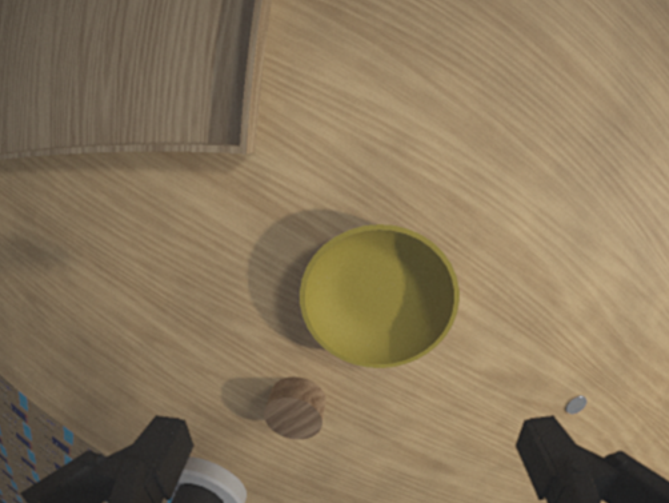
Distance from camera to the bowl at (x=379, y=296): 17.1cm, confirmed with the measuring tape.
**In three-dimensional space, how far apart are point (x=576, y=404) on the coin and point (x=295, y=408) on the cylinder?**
I get 17.1cm.

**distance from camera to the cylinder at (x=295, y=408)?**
The depth is 18cm.

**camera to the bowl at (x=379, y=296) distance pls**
The depth is 17.1cm.

